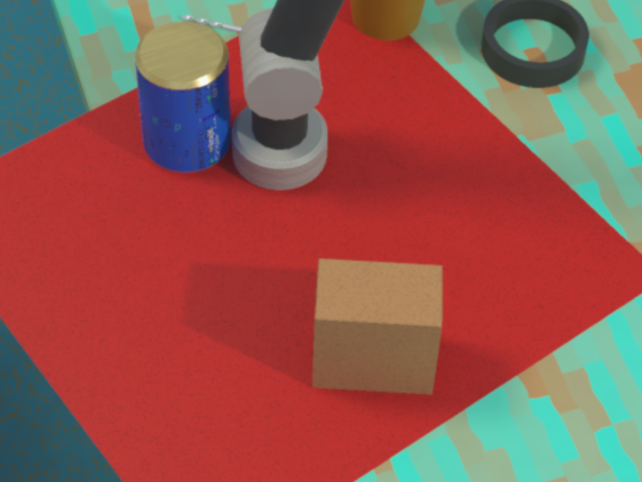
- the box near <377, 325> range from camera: 116.9 cm
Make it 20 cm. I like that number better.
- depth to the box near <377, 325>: 116.9 cm
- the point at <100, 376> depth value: 124.1 cm
